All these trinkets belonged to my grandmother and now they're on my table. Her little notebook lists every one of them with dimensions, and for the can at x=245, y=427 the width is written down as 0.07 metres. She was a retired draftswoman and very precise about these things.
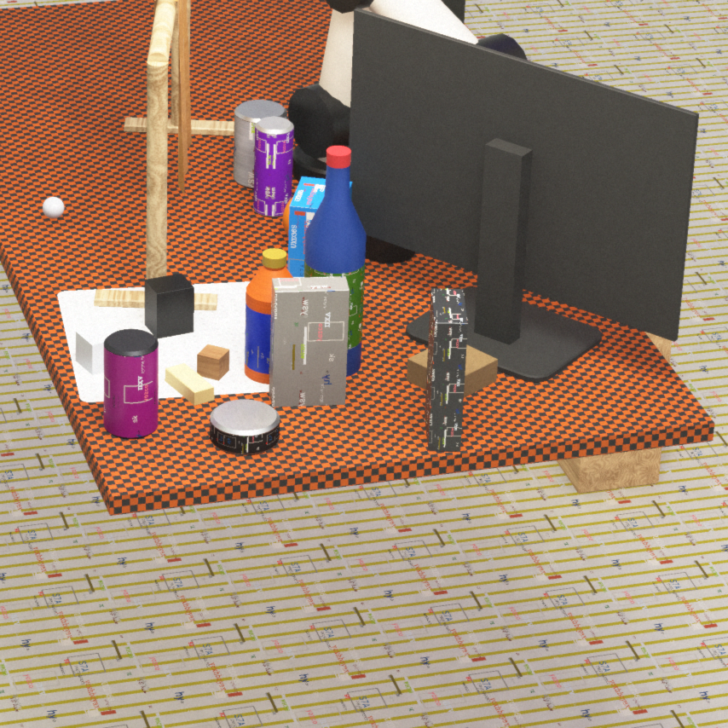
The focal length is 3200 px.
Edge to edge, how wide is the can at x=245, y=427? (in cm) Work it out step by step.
Real size ≈ 7.0 cm (from the question)
No estimate is needed, so the answer is 7.0 cm.
